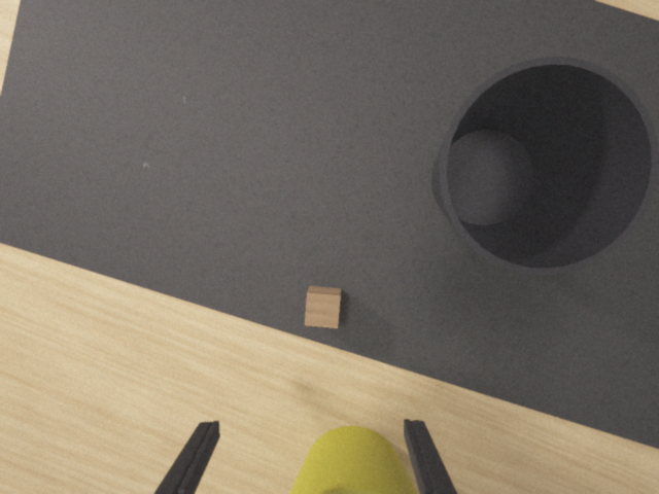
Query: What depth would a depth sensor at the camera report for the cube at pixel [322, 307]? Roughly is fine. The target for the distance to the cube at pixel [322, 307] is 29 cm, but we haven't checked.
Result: 24 cm
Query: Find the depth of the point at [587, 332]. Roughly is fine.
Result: 26 cm
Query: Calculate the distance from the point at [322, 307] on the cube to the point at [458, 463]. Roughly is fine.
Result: 14 cm
